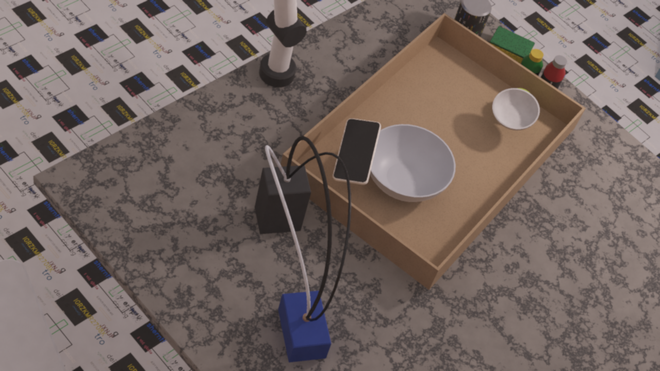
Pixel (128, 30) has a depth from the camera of 3.63 m.
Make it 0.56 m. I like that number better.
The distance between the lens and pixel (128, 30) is 3.63 m.
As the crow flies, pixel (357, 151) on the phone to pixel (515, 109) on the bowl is 0.41 m.
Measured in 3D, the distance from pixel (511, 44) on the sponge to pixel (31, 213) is 1.47 m.
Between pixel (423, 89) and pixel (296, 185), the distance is 0.53 m.
